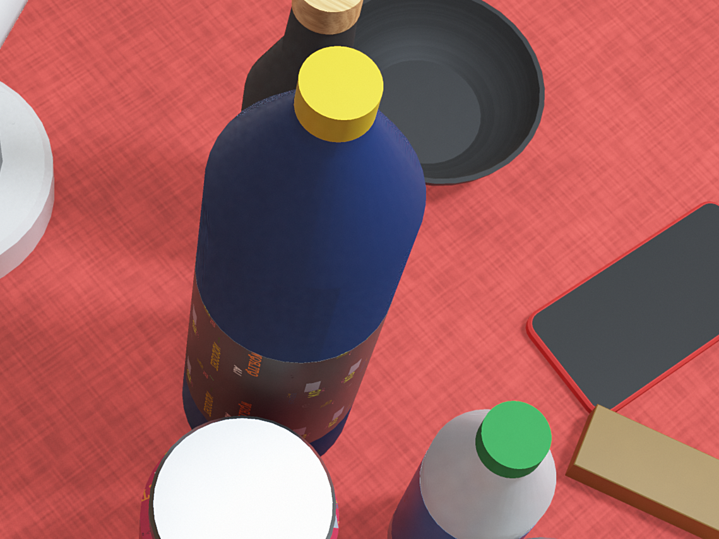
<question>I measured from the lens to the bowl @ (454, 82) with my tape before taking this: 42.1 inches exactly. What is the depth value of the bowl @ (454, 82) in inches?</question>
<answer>42.1 inches</answer>
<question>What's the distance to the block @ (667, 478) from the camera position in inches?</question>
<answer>37.6 inches</answer>
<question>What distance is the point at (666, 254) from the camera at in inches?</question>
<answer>40.6 inches</answer>
